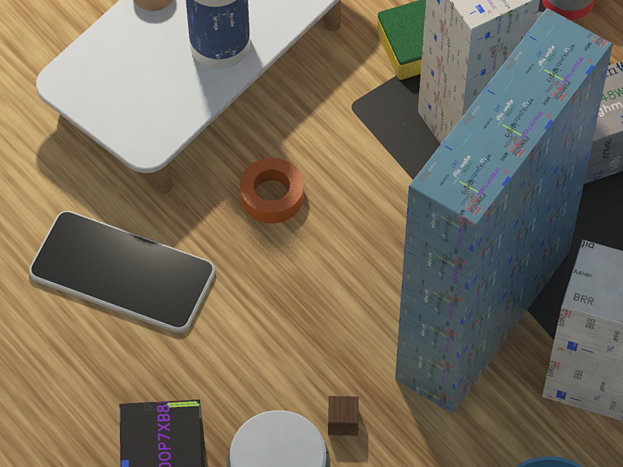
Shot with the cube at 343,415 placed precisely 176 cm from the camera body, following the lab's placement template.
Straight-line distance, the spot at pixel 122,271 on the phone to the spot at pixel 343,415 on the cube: 24 cm.
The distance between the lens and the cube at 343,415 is 176 cm.
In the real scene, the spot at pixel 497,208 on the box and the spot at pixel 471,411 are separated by 30 cm, point to point.
